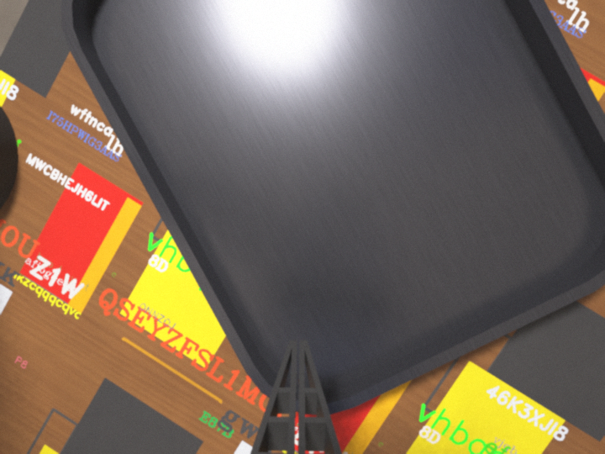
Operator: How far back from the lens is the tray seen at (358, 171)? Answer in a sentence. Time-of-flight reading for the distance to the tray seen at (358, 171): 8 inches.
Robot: The stated value is 8 inches.
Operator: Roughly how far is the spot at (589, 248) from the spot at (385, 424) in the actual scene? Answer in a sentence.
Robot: It comes to 5.5 inches.
